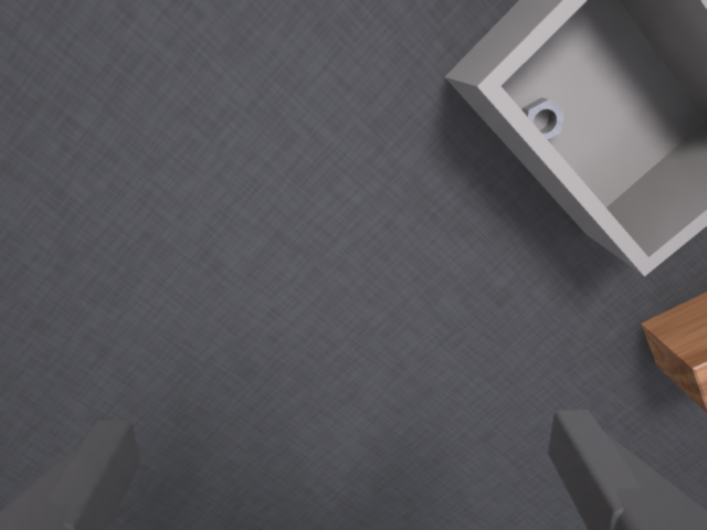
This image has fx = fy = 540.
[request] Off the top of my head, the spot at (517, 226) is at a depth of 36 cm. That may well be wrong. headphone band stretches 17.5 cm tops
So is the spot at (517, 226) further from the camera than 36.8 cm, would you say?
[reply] No.
